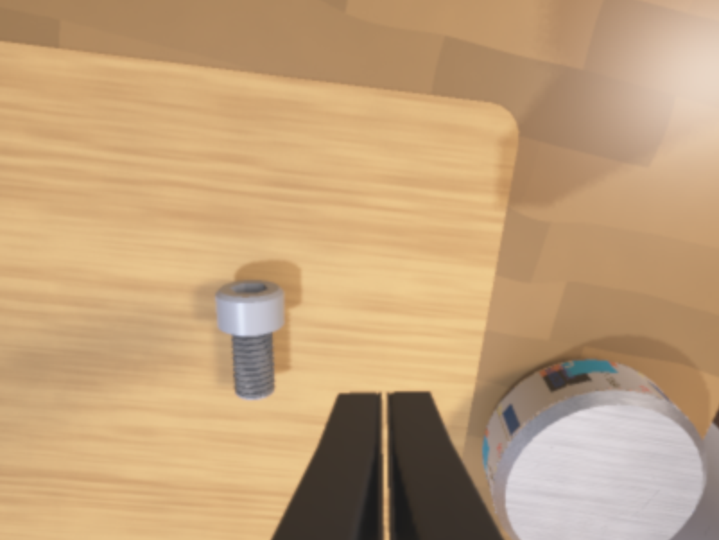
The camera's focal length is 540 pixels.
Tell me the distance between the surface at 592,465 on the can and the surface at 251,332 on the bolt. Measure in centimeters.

13.8 cm

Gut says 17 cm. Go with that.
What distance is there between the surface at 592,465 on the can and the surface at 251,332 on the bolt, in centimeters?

13.8 cm

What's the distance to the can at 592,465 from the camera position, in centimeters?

19.3 cm

